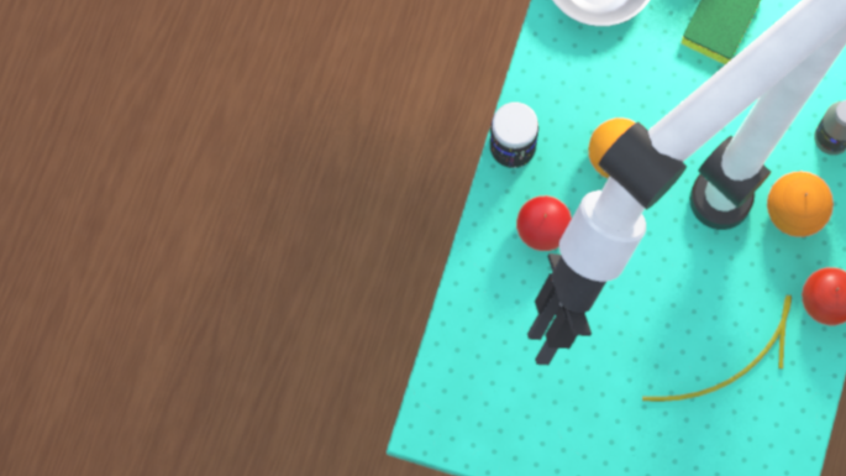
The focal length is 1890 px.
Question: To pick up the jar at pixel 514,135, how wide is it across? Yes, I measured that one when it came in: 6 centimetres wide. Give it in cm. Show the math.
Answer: Real size ≈ 6.0 cm (as stated)
There's nothing to calculate: the width is 6.0 cm.
